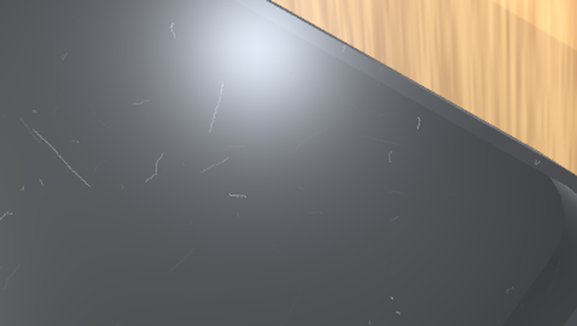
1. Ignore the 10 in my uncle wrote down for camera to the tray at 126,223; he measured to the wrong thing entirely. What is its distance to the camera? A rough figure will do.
~8 in
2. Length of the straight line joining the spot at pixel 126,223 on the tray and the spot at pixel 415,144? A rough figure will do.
~4 in
